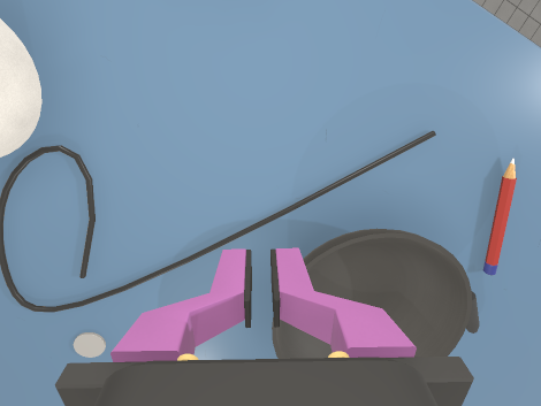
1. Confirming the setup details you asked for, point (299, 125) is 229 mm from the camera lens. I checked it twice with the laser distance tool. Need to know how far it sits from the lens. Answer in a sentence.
The depth of point (299, 125) is 229 mm.
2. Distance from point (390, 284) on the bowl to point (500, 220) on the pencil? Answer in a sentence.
A straight line from point (500, 220) on the pencil to point (390, 284) on the bowl would be 113 mm long.
